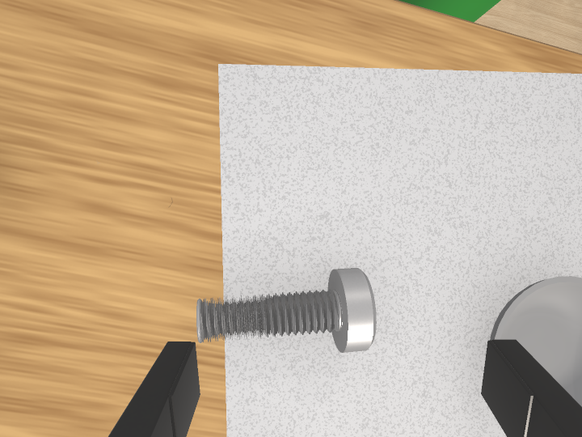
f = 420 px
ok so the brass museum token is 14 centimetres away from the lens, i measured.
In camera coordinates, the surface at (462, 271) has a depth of 22 centimetres.
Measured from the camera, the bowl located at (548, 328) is 23 centimetres away.
